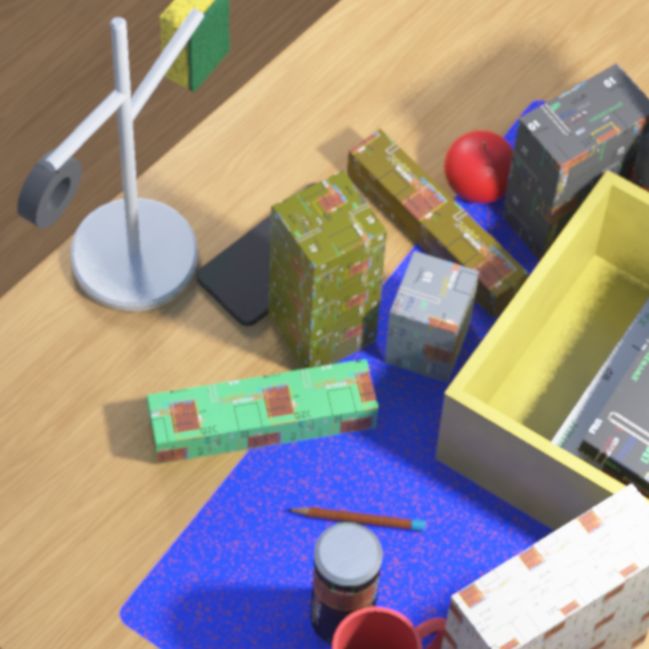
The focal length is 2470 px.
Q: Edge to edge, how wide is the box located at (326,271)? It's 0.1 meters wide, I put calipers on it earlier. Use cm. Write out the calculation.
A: Physical size = 10.0 cm (your figure)
Answer: 10.0 cm
